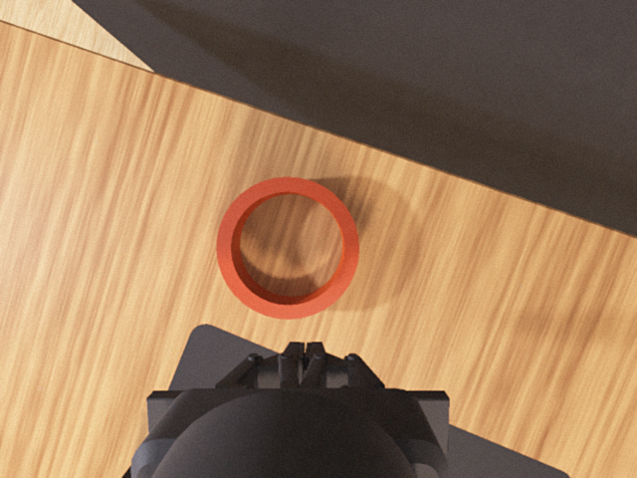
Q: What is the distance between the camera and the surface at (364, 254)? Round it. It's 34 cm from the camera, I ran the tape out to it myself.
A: 34 cm.
